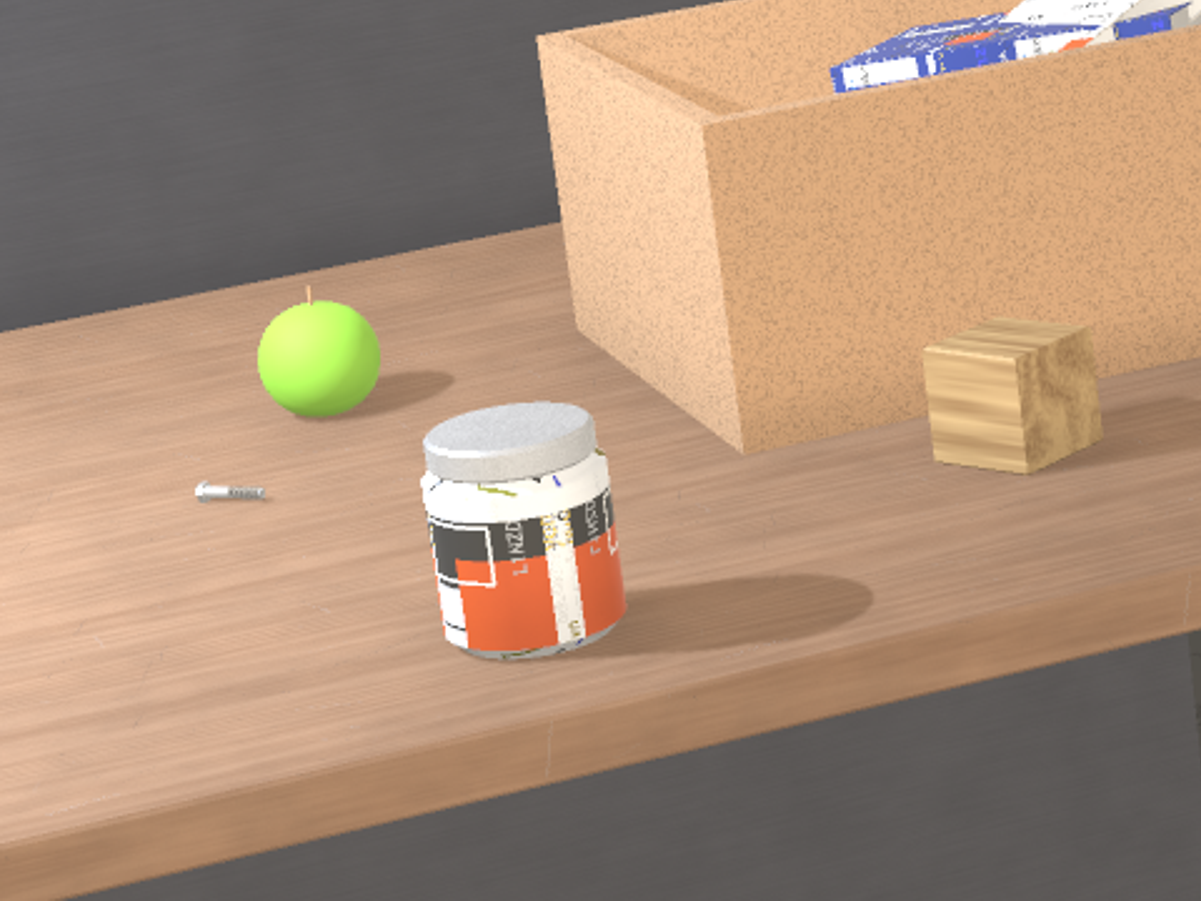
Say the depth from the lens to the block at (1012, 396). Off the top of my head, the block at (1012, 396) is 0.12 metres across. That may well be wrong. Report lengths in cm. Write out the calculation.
Real span: about 8.2 cm
Edge pixels: (930, 405), (1097, 387)
Span in pixels = sqrt((1097 - 930)^2 + (405 - 387)^2) = 168 px
Focal length: about 4310 px
Distance from the camera = focal length * real span / span in pixels = 4310 * 8.2 / 168 = 210.4 cm
